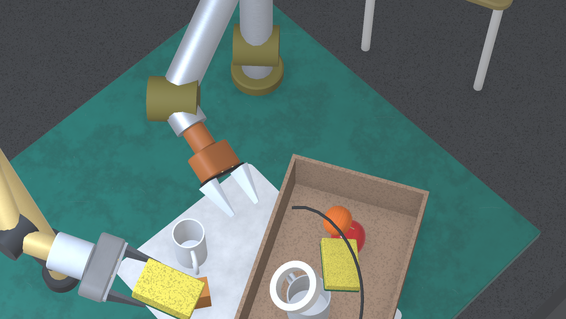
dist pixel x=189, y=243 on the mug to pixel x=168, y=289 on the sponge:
0.45 m
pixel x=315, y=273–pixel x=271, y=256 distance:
0.19 m
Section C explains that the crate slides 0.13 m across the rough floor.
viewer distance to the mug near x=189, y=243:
2.6 m
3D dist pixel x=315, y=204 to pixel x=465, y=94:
1.29 m
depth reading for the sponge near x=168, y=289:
2.15 m
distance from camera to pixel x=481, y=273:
2.57 m
